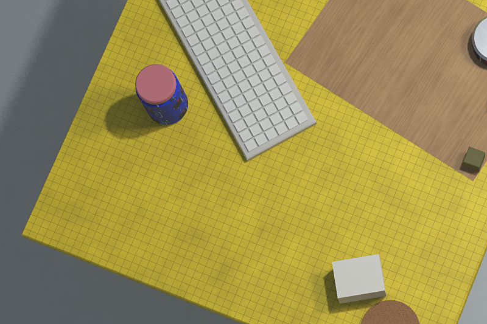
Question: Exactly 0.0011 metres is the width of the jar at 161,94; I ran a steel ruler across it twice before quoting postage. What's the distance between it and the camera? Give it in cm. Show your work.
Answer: 0.0011 metres can't be right, so I'll go by the picture.
Real size ≈ 6.7 cm
Endpoints: (143, 105), (179, 83)
Size in the image = √((179 - 143)² + (105 - 83)²) = 42 px
Focal length ≈ 1950 px
Distance = focal length · real size / size in the image = 1950 · 6.7 / 42 = 311.1 cm
